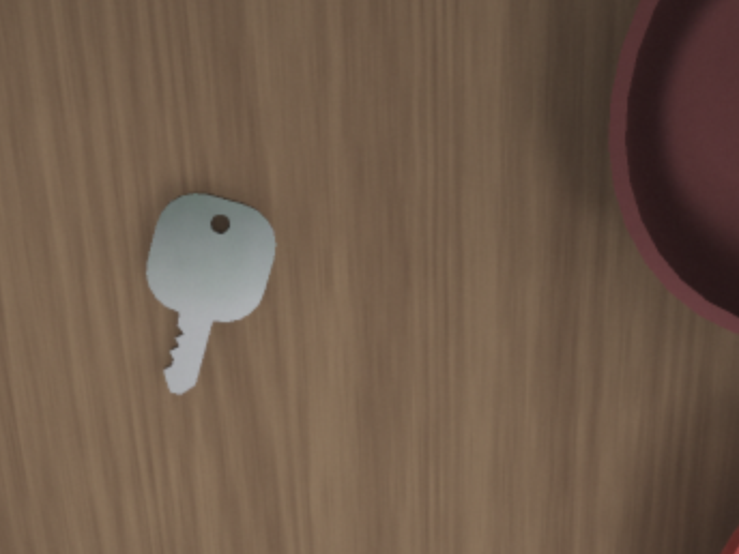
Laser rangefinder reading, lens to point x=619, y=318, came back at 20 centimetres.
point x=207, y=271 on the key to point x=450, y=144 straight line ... 5.6 centimetres
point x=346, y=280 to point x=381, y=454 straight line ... 4.2 centimetres
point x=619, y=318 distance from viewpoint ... 20 centimetres
